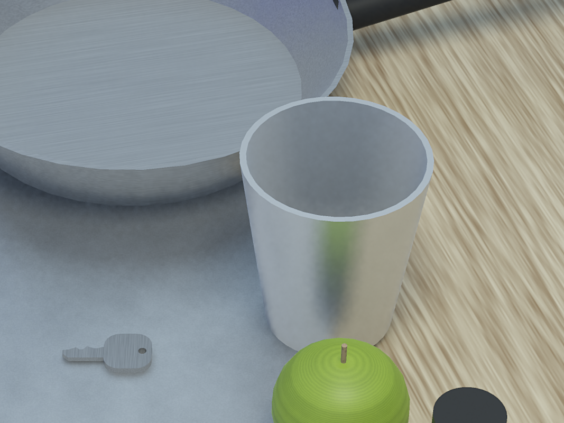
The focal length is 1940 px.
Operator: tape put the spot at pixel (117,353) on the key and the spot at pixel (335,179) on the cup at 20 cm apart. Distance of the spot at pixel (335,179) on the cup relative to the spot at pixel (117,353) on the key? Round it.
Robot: The stated value is 20 cm.
